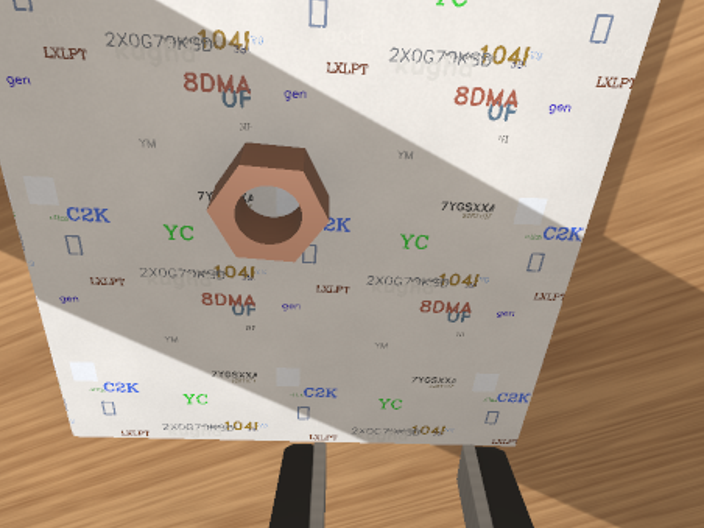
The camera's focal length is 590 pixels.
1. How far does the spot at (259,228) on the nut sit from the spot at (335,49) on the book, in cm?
About 4.8 cm
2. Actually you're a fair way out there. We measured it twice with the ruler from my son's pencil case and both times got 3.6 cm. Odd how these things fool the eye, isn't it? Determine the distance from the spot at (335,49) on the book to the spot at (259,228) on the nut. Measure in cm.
3.6 cm
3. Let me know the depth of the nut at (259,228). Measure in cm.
About 11.2 cm
